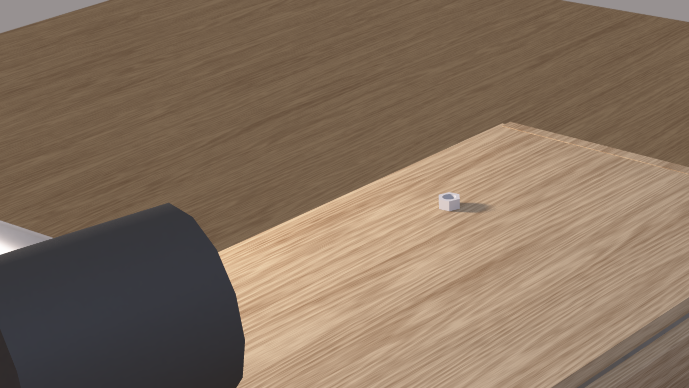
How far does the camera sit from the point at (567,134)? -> approx. 471.7 cm
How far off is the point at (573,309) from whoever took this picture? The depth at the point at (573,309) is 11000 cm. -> Roughly 81.4 cm. The 11000 cm figure must have the wrong number or unit.
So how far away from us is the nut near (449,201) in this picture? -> approx. 93.9 cm
